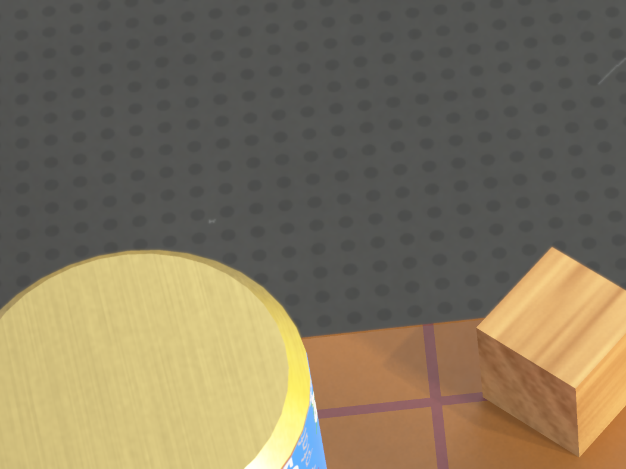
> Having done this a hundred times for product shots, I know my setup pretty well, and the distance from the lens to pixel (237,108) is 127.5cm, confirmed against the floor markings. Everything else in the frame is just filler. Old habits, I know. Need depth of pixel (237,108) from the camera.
It's 127.5cm away.
